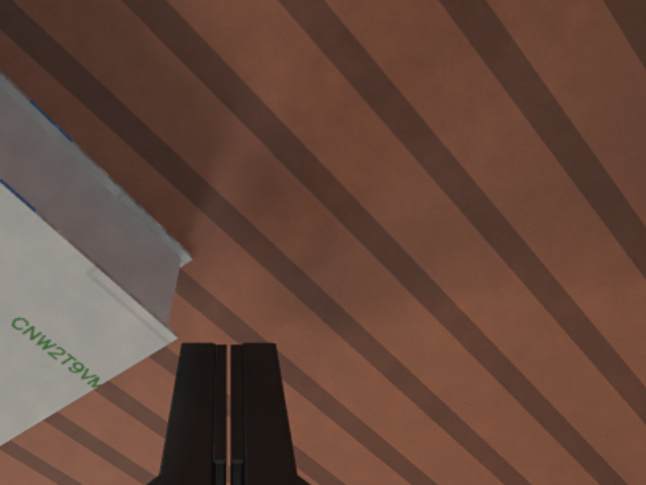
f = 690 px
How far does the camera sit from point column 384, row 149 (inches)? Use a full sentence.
The camera is separated from point column 384, row 149 by 5.4 inches.
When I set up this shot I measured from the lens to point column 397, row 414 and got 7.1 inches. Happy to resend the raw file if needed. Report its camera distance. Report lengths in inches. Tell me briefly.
The scene depth at point column 397, row 414 is 7.1 inches.
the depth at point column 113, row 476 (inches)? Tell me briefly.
Point column 113, row 476 sits 7.6 inches from the camera.
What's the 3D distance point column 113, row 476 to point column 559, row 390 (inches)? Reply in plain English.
Straight-line distance, point column 113, row 476 to point column 559, row 390: 4.8 inches.
